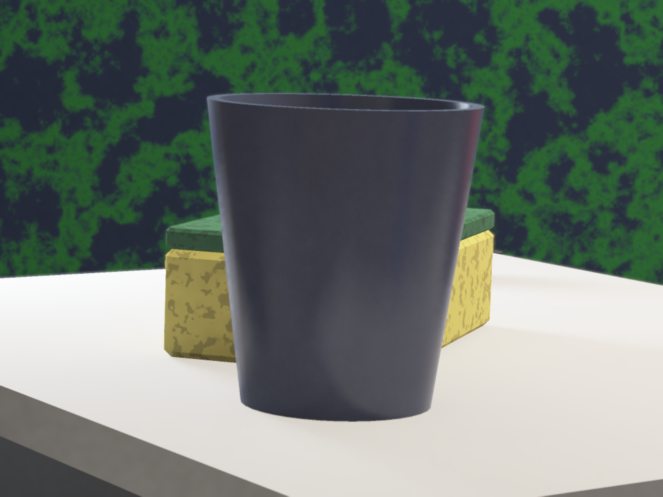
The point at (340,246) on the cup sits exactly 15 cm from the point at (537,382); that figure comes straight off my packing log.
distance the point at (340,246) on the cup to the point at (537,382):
15 cm
